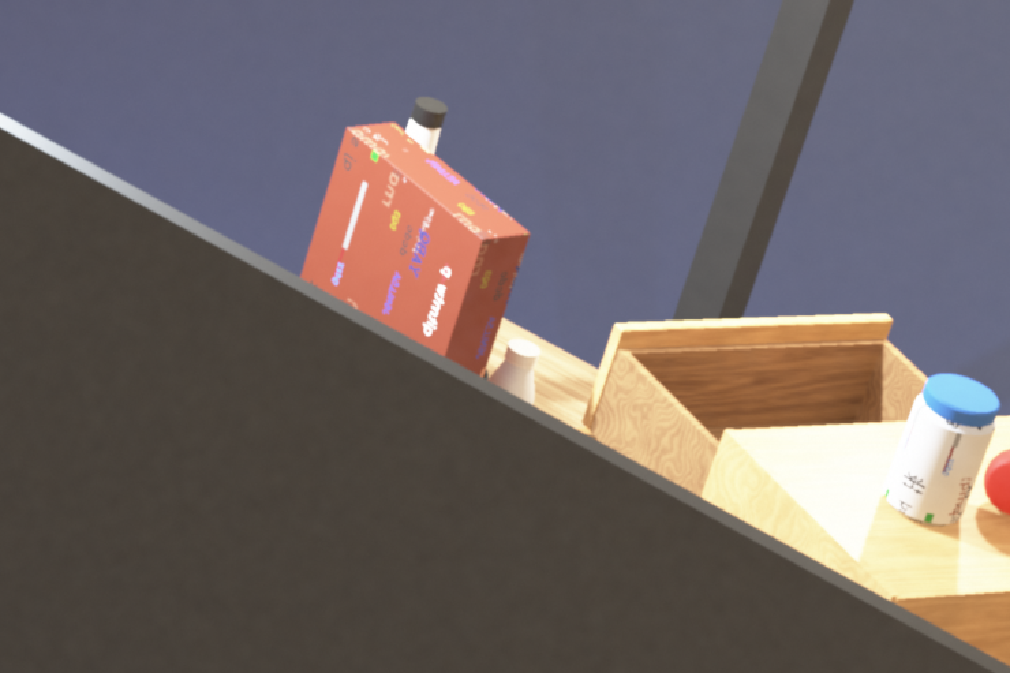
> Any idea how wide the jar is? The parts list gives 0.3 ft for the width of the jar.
0.3 ft
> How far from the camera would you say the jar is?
Approx. 21.6 ft
